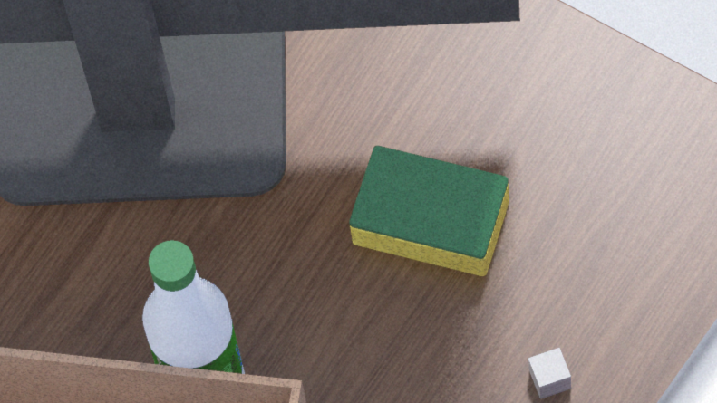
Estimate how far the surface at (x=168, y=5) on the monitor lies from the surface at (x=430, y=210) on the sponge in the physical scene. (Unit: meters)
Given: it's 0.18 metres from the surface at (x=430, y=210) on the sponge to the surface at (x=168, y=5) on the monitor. 0.18 metres
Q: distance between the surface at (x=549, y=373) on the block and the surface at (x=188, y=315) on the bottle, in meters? 0.21 metres
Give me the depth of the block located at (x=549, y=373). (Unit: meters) 2 metres
